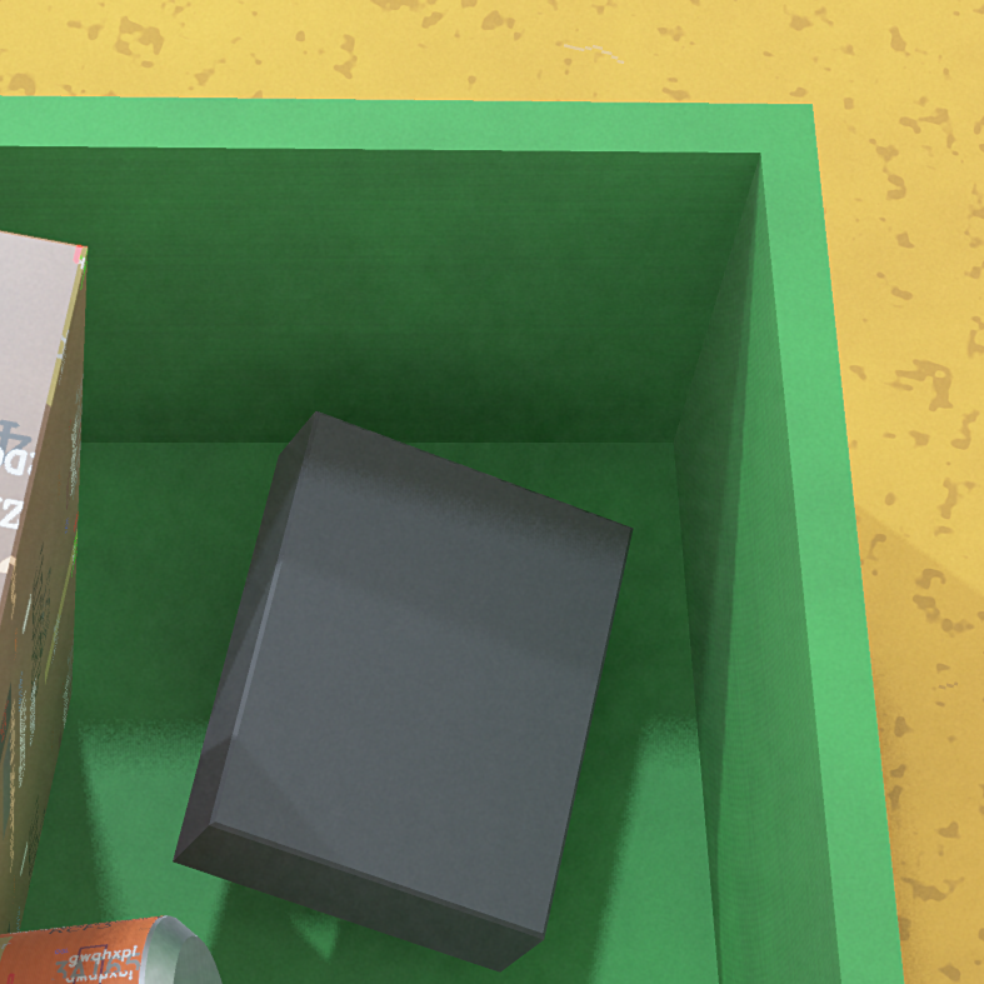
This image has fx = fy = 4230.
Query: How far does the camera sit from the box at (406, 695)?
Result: Seen from the camera, the box at (406, 695) lies at a depth of 0.816 m.
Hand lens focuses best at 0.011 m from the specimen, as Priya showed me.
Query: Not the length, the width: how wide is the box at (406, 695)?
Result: The span of the box at (406, 695) from edge to edge is 0.072 m.
